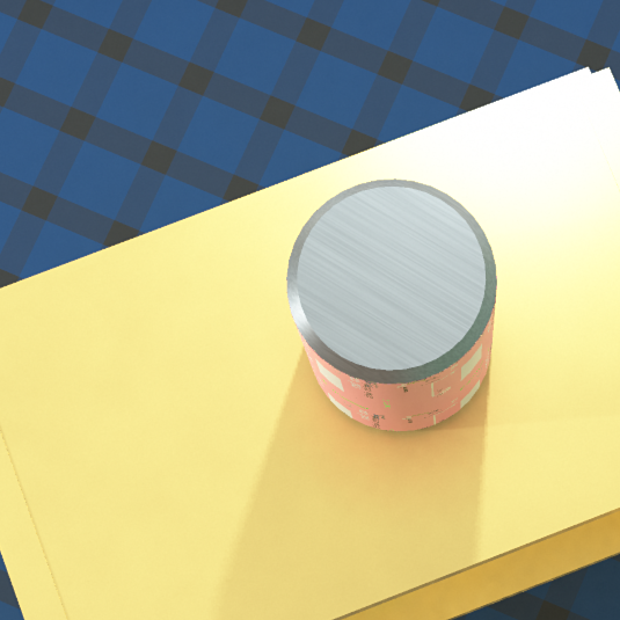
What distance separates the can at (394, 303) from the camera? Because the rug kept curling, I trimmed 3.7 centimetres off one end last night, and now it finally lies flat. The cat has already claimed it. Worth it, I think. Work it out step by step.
True span ≈ 7.2 cm
Opposite edges: (289, 304), (495, 304)
Apparent span = 495 - 289 = 206 px
Focal length ≈ 1910 px
Distance from the camera = focal length * true span / apparent span = 1910 * 7.2 / 206 = 66.8 cm
